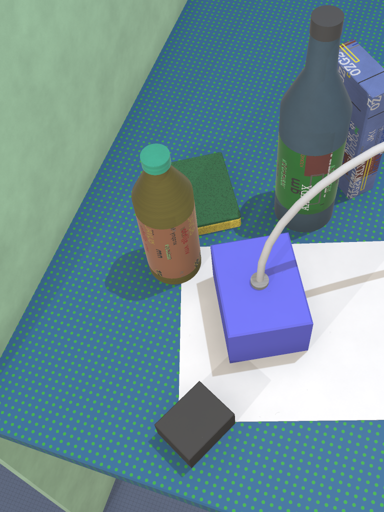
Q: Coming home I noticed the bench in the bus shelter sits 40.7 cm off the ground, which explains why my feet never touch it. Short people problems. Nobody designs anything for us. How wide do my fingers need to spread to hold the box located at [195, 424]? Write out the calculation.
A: Depth ≈ 67.1 cm
Endpoints: (171, 447), (219, 399)
Apparent size = √((219 − 171)² + (447 − 399)²) = 68 px
Focal length ≈ 640 px
True size = depth × apparent size / focal length = 67.1 × 68 / 640 = 7.1 cm
